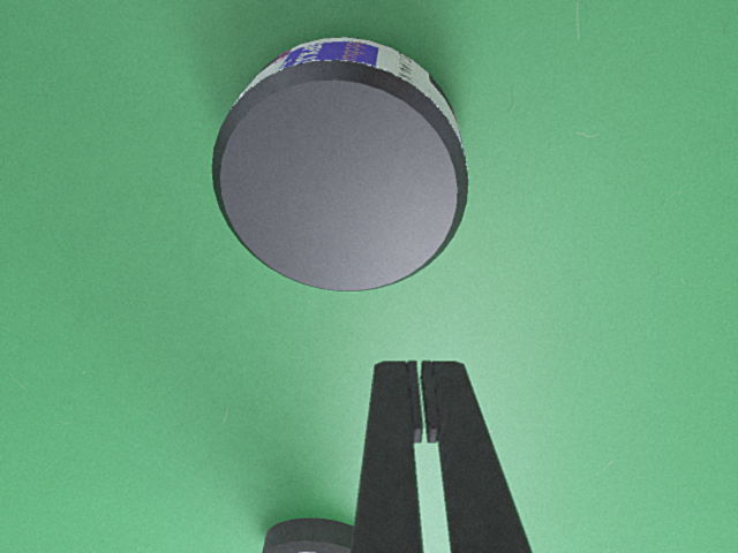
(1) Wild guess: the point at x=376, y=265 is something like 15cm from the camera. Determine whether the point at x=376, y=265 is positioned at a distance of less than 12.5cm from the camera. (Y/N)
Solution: N
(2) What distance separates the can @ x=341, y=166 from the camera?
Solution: Approximately 15.4cm.
